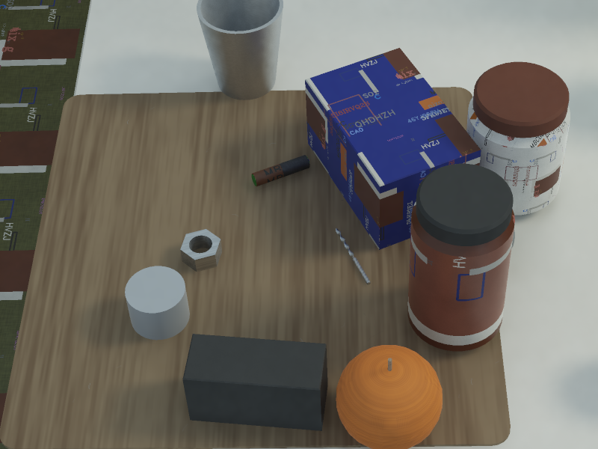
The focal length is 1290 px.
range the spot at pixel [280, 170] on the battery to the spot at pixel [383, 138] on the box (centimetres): 9.9
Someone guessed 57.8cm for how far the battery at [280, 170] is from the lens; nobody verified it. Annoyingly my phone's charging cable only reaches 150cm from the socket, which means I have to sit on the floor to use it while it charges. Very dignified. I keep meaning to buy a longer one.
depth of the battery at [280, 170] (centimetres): 96.3
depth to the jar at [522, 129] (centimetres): 86.8
